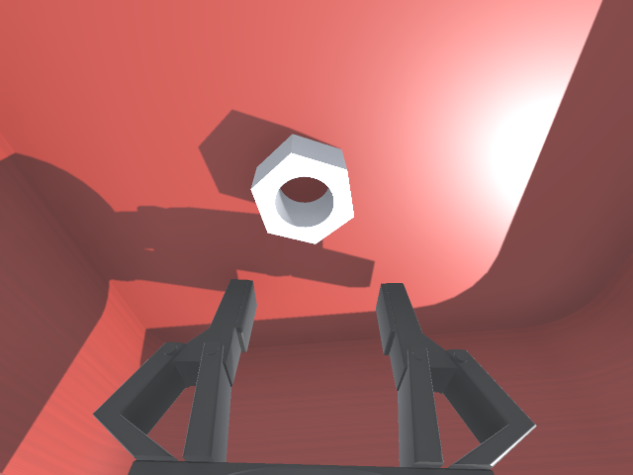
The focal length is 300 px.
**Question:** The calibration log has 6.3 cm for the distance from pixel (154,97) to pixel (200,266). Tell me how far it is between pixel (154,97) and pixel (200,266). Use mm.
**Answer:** 63 mm.

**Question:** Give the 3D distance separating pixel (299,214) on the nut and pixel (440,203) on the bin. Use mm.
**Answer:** 50 mm.

